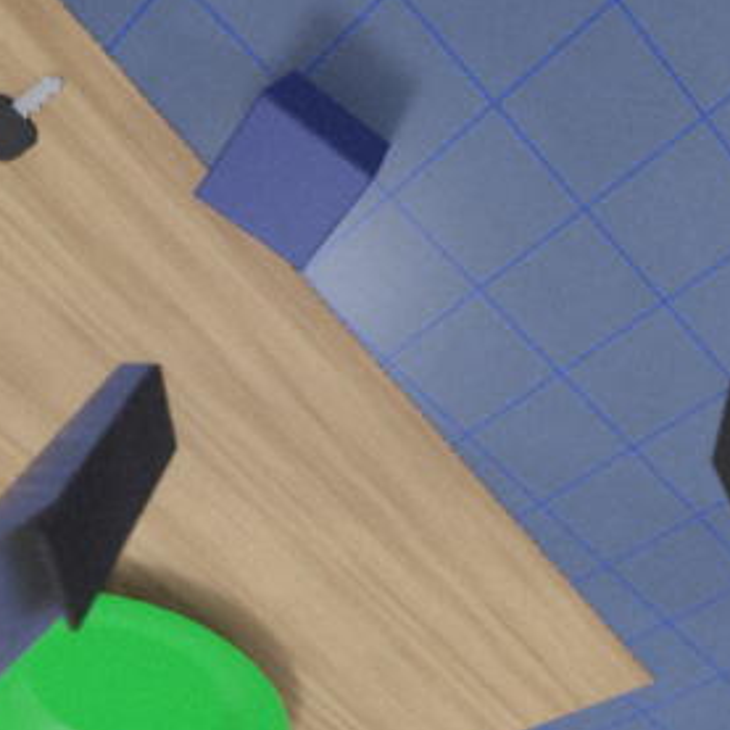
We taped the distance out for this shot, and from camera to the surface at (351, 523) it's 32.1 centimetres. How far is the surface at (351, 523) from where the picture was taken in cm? 32.1
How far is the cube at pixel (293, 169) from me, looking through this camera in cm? 19.2
